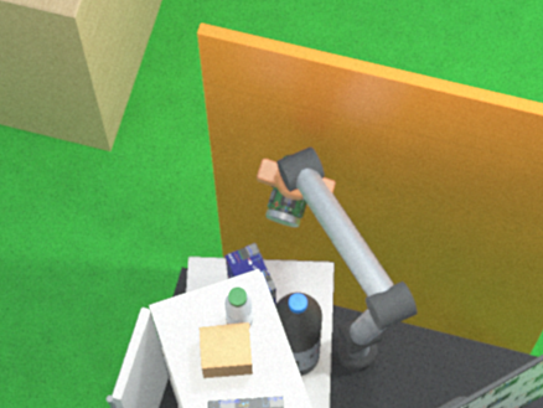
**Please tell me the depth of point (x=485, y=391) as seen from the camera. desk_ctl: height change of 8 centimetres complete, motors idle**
~232 centimetres.

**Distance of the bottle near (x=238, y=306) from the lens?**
~228 centimetres.

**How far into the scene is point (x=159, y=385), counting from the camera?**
~269 centimetres.

